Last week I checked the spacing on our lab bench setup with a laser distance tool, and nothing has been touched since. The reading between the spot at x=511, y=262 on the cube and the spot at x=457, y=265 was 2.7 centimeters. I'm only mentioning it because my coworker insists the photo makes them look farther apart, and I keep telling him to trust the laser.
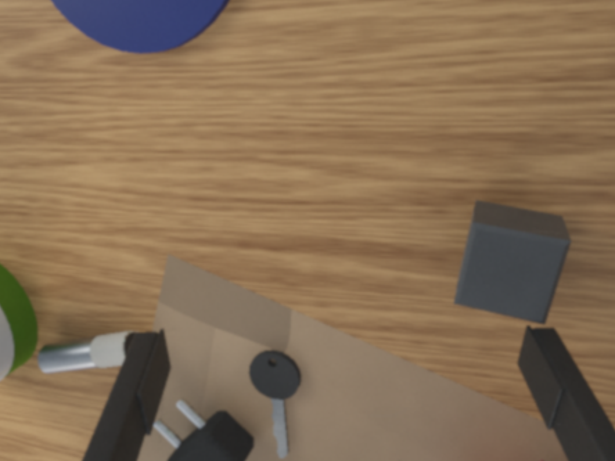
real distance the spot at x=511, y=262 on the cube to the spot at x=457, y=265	2.7 centimeters
